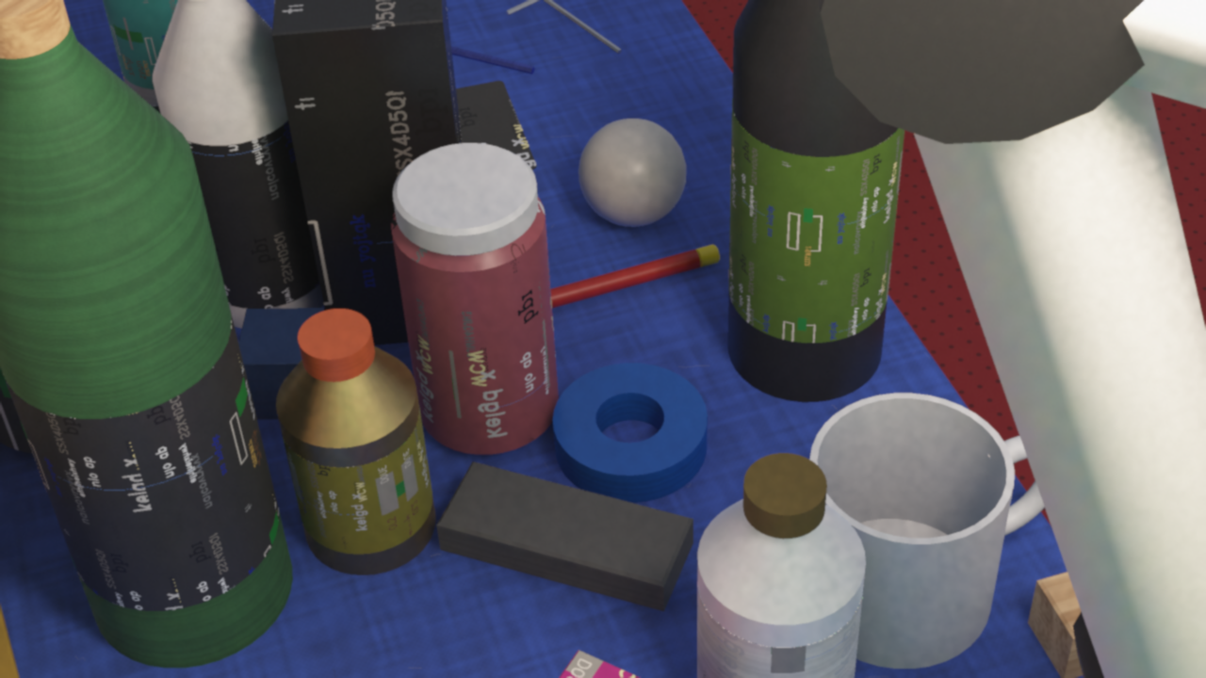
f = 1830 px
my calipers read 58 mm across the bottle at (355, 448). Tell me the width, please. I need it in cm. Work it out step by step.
Physical span ≈ 5.8 cm (your figure)
No estimate is needed, so the answer is 5.8 cm.
